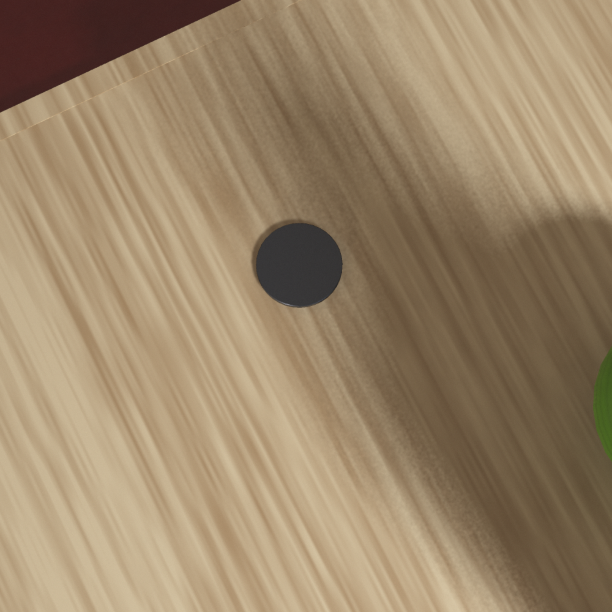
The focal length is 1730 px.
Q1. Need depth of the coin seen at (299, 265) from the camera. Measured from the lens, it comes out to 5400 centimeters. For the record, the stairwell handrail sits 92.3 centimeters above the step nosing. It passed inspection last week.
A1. 5400 centimeters can't be right. It looks like about 50.4 centimeters.

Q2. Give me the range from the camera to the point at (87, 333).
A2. Roughly 50.1 centimeters

